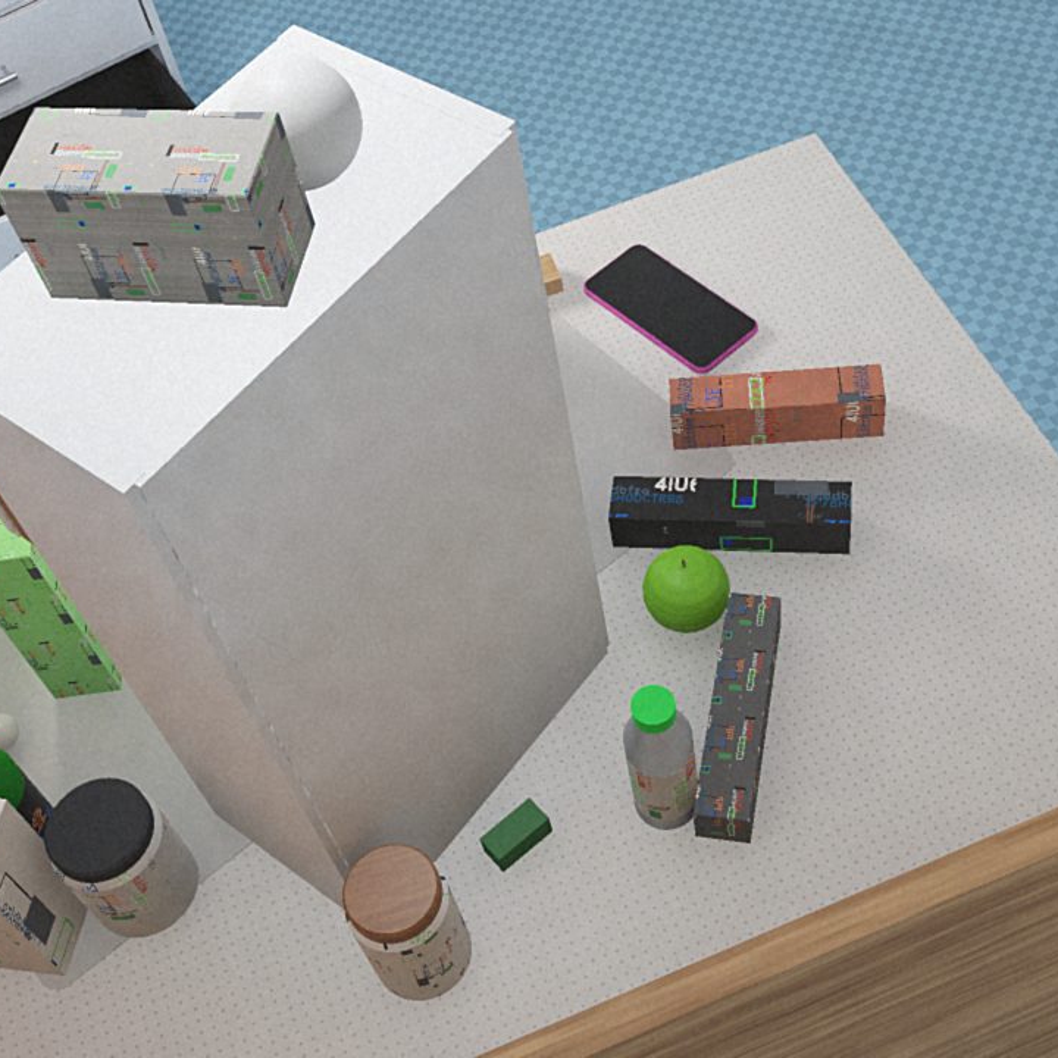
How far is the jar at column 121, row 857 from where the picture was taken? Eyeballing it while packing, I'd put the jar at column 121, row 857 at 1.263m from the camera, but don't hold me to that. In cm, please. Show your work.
Real span ≈ 7.7 cm
Endpoints: (78, 897), (165, 817)
Span in the image = √((165 − 78)² + (897 − 817)²) = 118 px
Focal length ≈ 1620 px
Depth = focal length × real span / span in the image = 1620 × 7.7 / 118 = 105.7 cm
